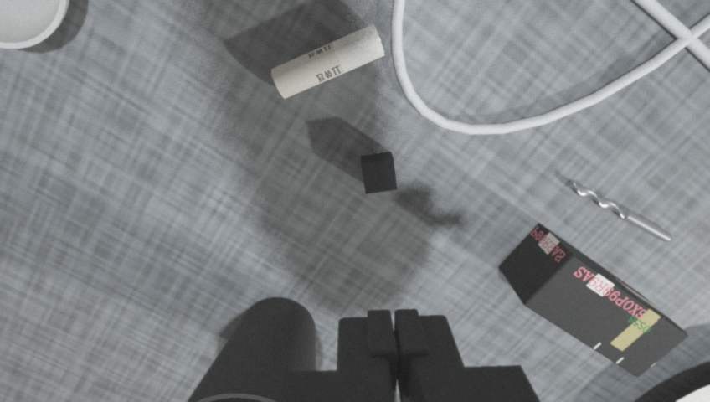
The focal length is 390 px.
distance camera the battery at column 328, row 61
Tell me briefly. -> Close to 8.6 in.
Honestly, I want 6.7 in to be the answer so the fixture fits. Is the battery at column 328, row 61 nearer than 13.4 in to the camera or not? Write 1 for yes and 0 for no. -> 1
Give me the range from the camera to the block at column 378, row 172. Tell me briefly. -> 9.4 in or so.
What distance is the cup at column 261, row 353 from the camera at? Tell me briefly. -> It's 9 in away.
